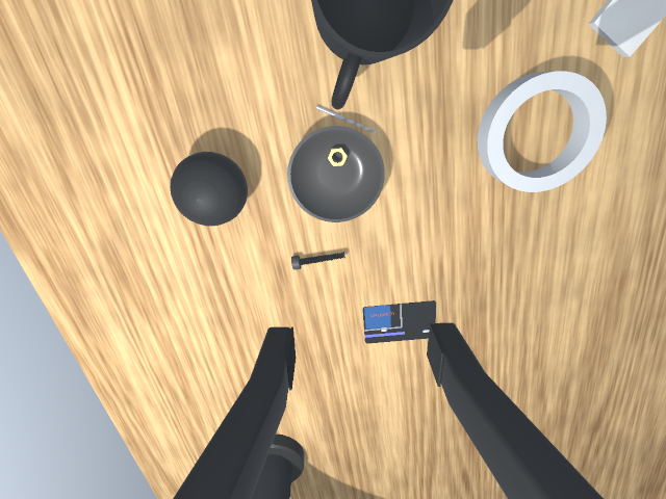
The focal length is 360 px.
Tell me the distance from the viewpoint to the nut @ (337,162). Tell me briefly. Maybe 34.5 cm.
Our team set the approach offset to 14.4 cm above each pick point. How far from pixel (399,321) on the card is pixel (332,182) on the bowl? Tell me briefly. Around 18.8 cm.
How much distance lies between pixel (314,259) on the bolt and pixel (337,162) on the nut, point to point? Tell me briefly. Around 10.6 cm.
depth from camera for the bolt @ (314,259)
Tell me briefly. 39 cm from the camera.
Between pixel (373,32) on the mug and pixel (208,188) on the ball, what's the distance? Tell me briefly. roughly 19 cm
